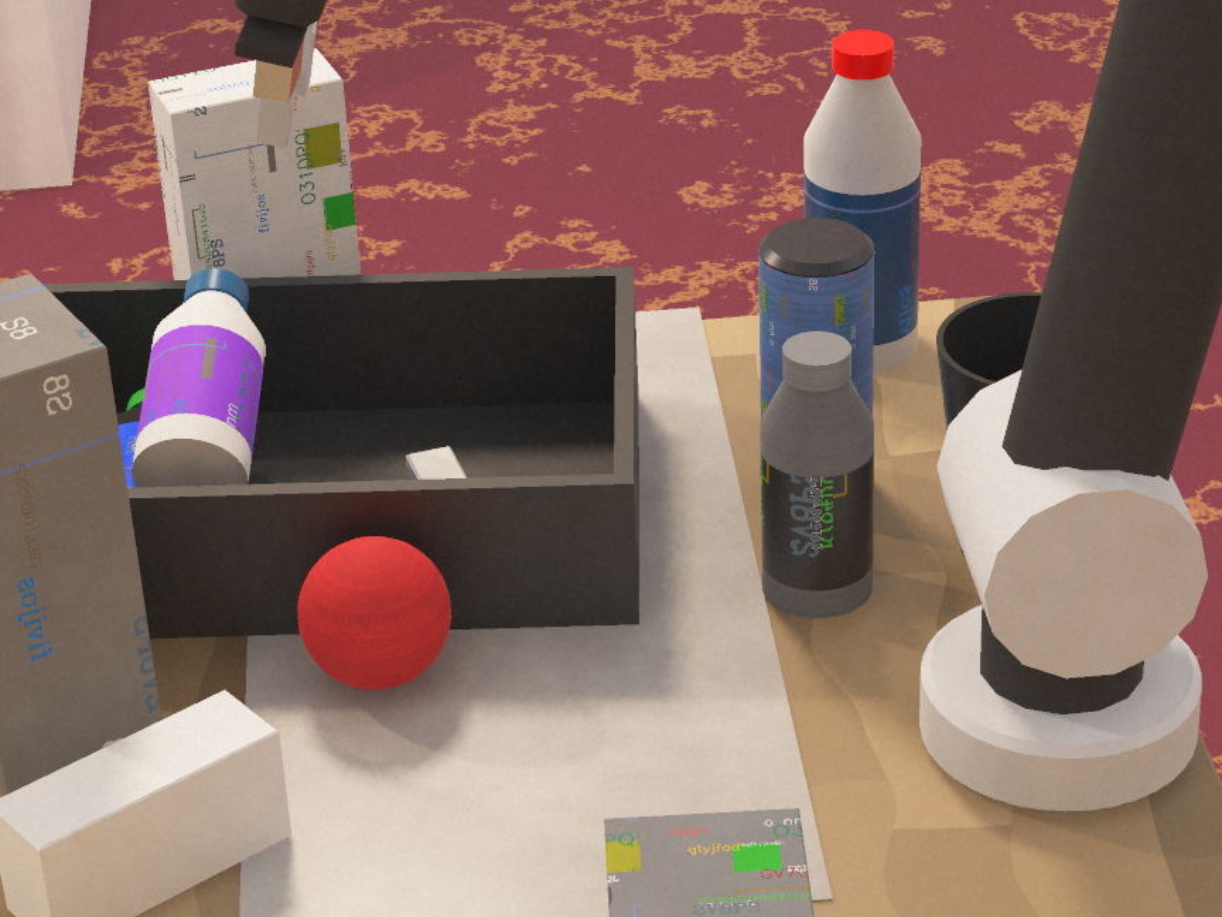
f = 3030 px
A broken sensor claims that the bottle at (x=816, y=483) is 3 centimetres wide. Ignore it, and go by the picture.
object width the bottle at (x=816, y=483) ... 5 centimetres
